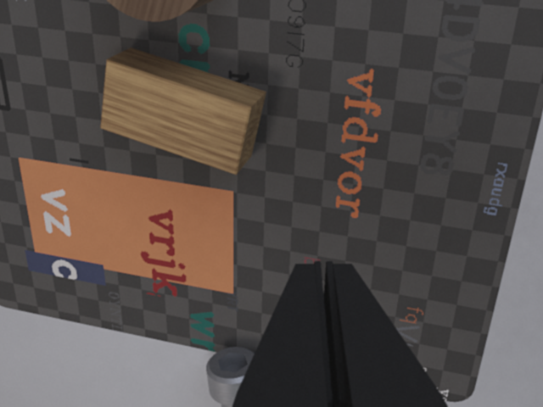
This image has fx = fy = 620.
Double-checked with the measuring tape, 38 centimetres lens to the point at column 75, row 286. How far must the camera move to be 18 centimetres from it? It works out to 20 centimetres.
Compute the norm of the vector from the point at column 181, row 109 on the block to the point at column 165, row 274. It comes to 11.5 centimetres.
